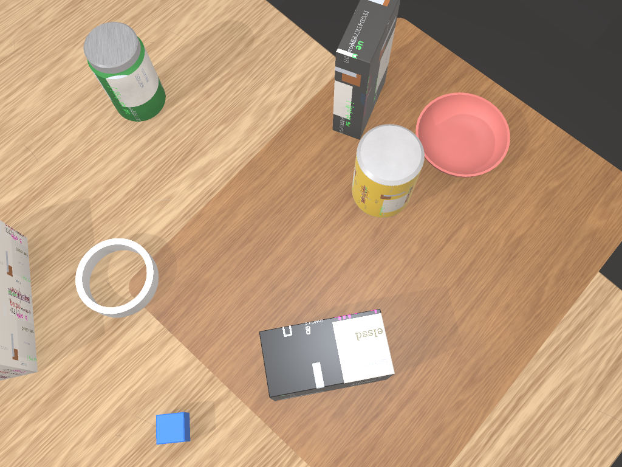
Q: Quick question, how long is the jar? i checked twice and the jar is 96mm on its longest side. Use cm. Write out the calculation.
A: Physical size = 9.6 cm (given)
There's nothing to calculate: the length is 9.6 cm.
